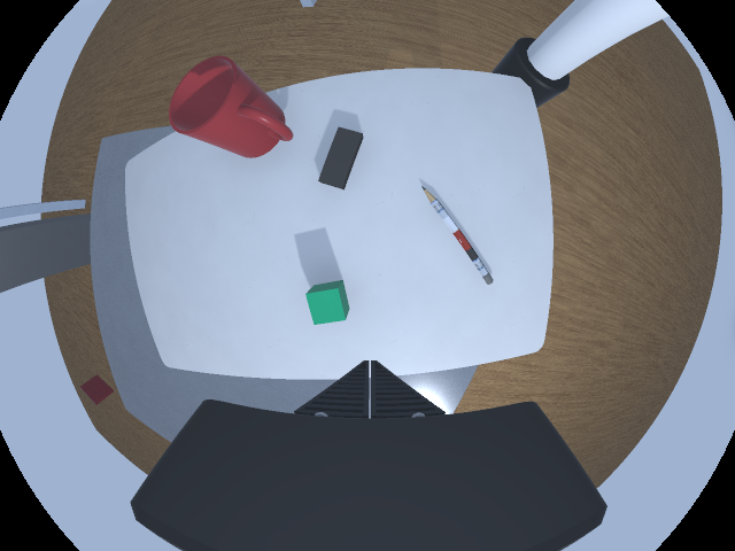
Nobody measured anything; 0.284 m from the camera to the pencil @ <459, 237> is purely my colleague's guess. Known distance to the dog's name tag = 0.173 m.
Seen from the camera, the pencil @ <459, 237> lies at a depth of 0.243 m.
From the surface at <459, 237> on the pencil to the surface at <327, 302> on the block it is 0.15 m.
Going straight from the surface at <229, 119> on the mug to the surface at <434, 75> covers 0.222 m.
